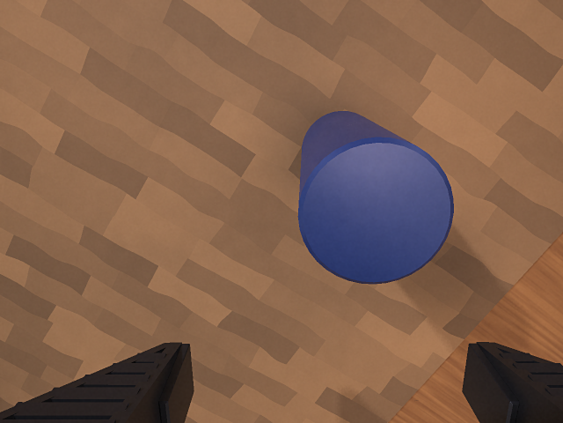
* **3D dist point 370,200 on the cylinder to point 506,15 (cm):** 11.1
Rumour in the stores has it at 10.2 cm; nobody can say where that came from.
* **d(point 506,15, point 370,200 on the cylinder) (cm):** 11.1
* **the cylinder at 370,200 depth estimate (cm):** 8.1
